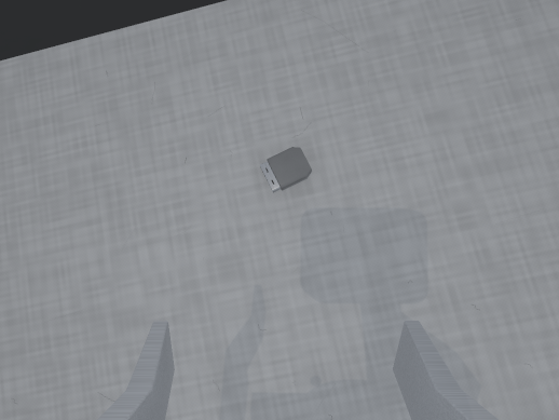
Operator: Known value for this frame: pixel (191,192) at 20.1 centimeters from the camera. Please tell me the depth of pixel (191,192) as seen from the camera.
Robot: It's 20.1 centimeters away.
